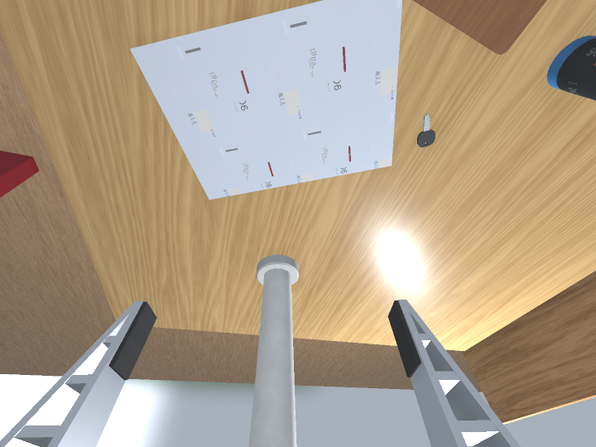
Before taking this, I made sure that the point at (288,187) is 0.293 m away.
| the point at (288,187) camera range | 0.293 m |
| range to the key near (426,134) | 0.256 m |
